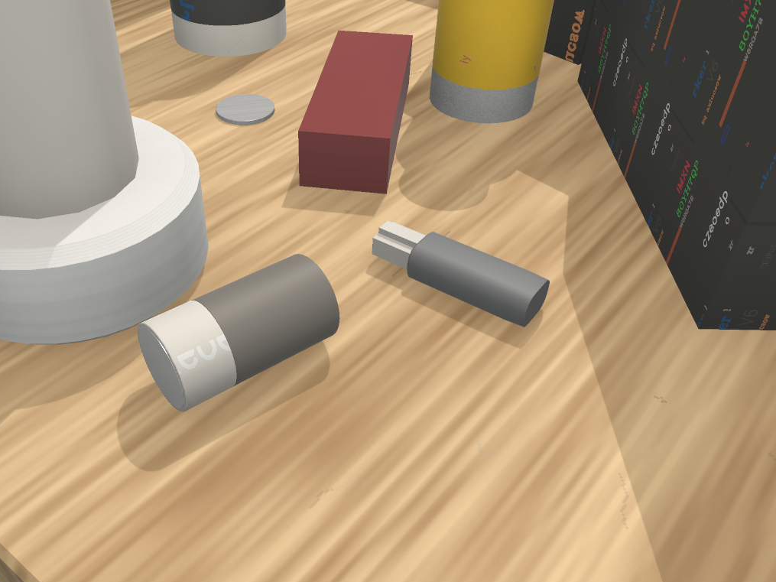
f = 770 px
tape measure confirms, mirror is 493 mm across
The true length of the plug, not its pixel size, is 57 mm.
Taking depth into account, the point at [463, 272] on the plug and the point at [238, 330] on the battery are 76 mm apart.
